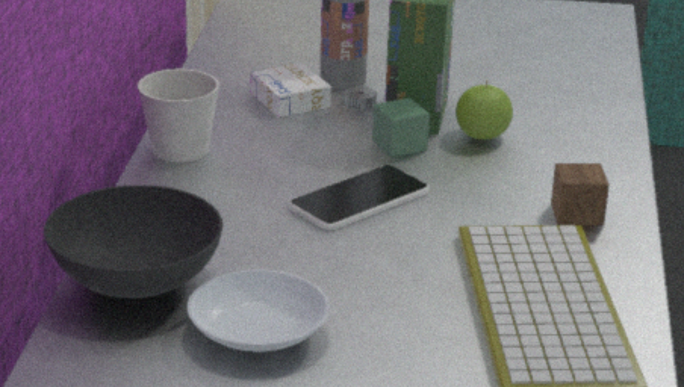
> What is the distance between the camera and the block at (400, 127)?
1.75 metres
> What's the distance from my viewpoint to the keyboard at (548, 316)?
1.43 metres
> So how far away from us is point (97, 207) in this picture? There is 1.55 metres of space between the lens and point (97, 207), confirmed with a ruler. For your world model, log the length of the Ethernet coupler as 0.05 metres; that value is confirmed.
1.55 metres
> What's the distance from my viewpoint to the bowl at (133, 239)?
1.56 metres
